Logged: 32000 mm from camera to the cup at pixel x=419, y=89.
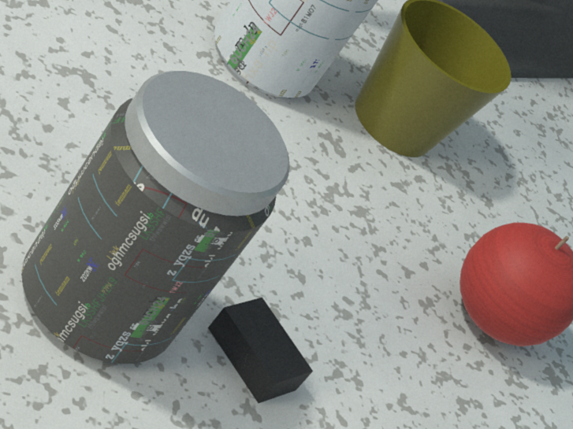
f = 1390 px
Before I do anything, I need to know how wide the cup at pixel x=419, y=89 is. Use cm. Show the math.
32000 mm can't be right, so I'll go by the picture.
Depth: about 88.1 cm
Edges: (378, 56), (481, 108)
Apparent size = sqrt((481 - 378)^2 + (108 - 56)^2) = 115 px
Real size = depth * apparent size / focal length = 88.1 * 115 / 1390 = 7.3 cm
